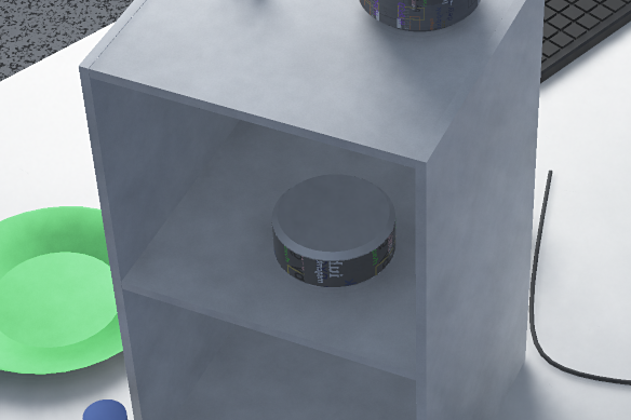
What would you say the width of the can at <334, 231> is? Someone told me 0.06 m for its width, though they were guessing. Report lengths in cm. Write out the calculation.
Distance from the camera ≈ 131.7 cm
Edges: (273, 233), (395, 228)
Size in the image = √((395 - 273)² + (233 - 228)²) = 122 px
Focal length ≈ 1940 px
Real size = distance from the camera × size in the image / focal length = 131.7 × 122 / 1940 = 8.3 cm
